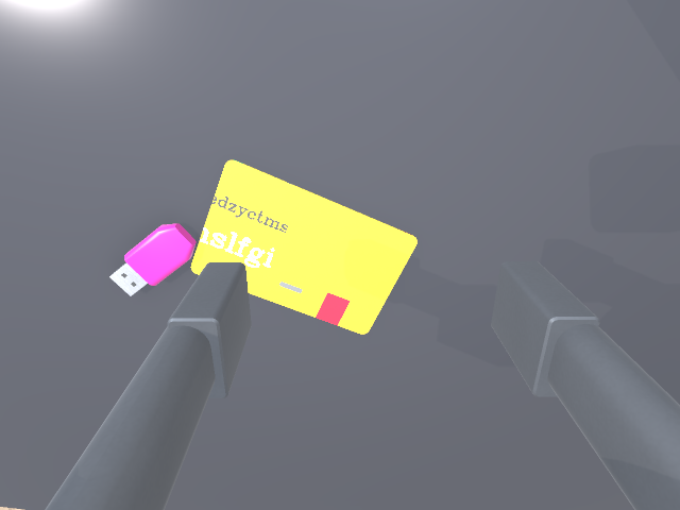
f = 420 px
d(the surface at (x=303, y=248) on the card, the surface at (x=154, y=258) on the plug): 6.1 cm
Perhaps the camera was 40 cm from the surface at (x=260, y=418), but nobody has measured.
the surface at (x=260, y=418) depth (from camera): 22.1 cm
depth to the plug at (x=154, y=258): 17.5 cm
